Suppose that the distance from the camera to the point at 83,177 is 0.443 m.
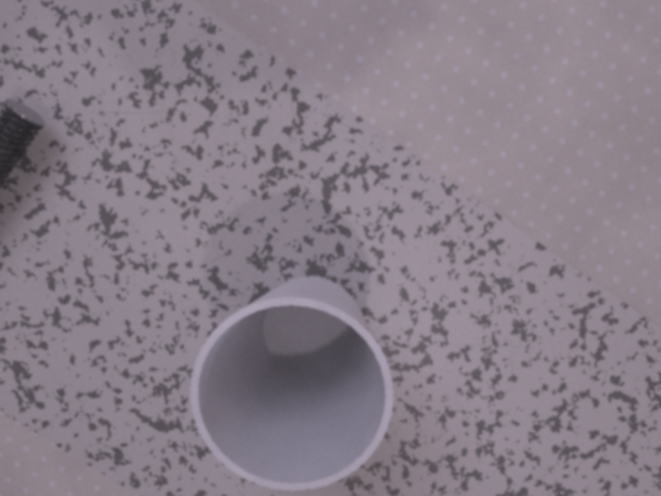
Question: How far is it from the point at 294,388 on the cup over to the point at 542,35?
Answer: It comes to 0.257 m.

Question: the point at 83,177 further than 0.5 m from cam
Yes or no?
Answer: No.

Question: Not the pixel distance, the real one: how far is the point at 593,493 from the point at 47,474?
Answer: Straight line: 0.36 m.

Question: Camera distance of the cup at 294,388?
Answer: The camera is 0.43 m from the cup at 294,388.

